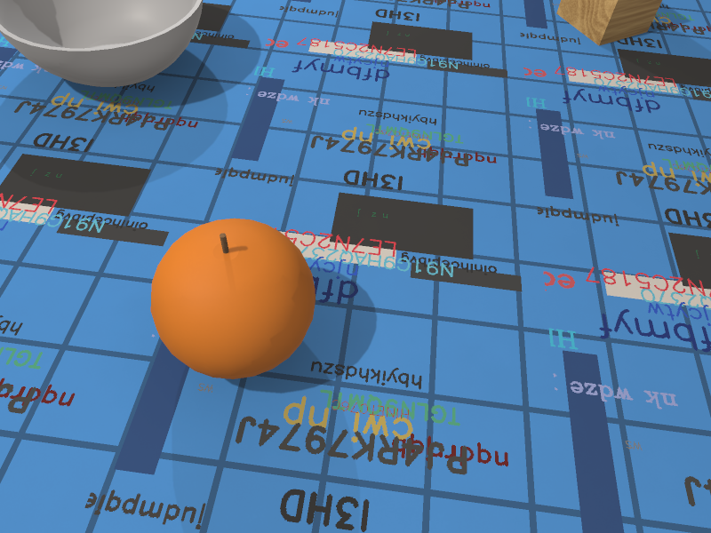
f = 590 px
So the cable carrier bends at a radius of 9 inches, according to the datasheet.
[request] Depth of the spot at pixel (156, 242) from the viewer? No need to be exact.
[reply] Depth: 13 inches.
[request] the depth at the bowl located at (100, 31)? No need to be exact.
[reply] The camera is 18 inches from the bowl located at (100, 31).
